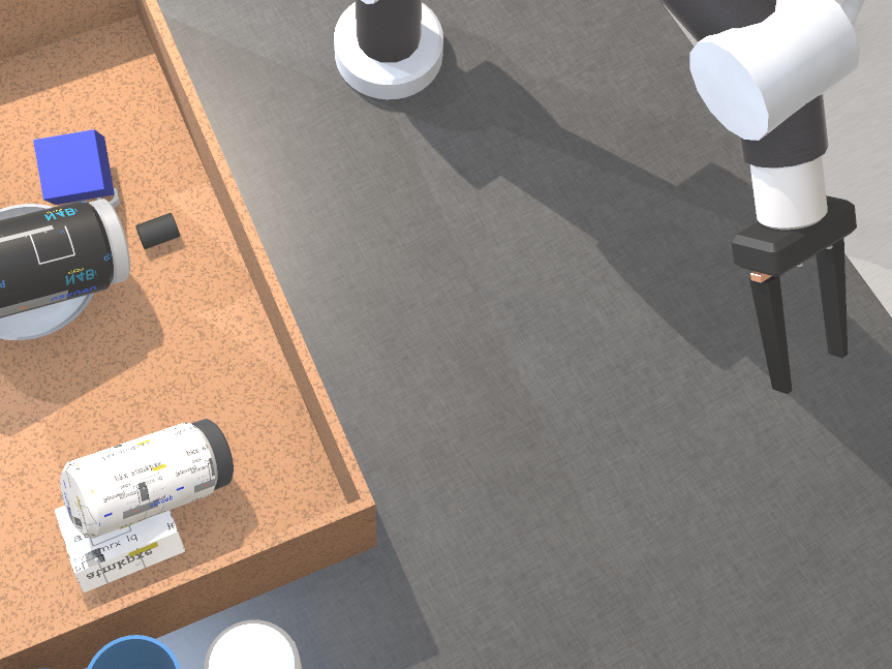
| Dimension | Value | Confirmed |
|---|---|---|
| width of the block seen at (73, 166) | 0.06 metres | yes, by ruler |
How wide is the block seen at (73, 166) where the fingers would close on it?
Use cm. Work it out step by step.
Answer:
Real size: about 6.0 cm, as given
There's nothing to calculate: the width is 6.0 cm.
